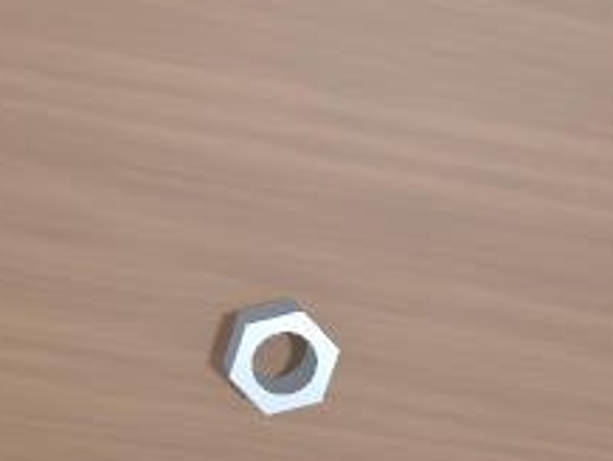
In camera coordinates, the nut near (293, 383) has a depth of 122 millimeters.
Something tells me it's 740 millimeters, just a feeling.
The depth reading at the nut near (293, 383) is 122 millimeters.
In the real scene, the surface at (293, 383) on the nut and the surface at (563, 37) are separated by 57 millimeters, point to point.
